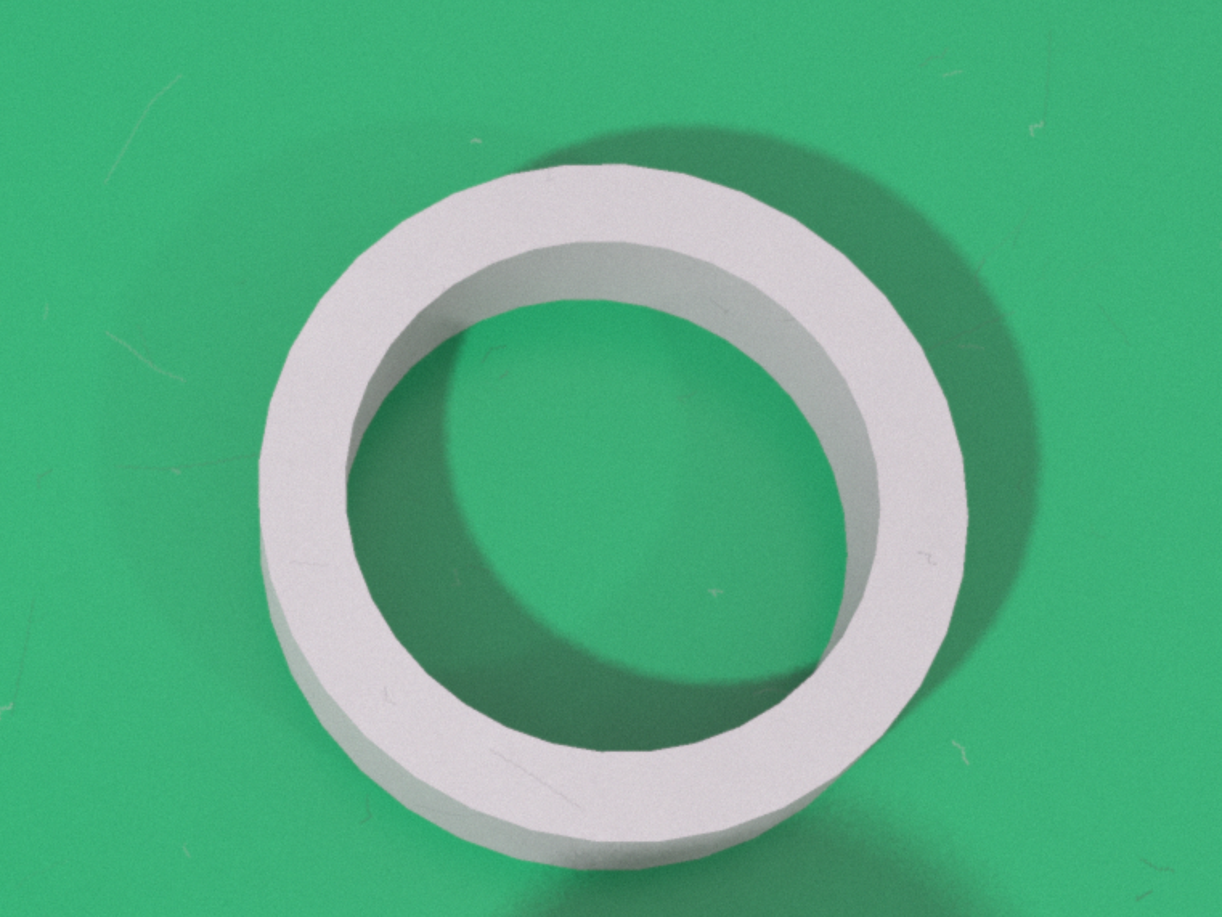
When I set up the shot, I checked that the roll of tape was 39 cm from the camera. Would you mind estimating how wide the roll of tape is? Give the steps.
Distance from the camera ≈ 39.0 cm (your figure)
Edge pixels: (260, 517), (967, 517)
Size in the image = 967 − 260 = 707 px
Focal length ≈ 2750 px
Physical size = distance from the camera × size in the image ÷ focal length = 39.0 × 707 ÷ 2750 = 10.0 cm
